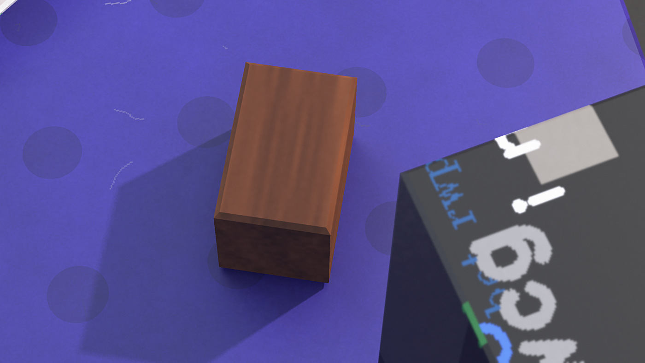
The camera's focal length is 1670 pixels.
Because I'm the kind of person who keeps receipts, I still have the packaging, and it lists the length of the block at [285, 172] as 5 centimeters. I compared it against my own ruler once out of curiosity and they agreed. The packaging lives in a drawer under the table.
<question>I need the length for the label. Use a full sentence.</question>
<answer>The longest visible dimension of the block at [285, 172] is 5 centimeters.</answer>
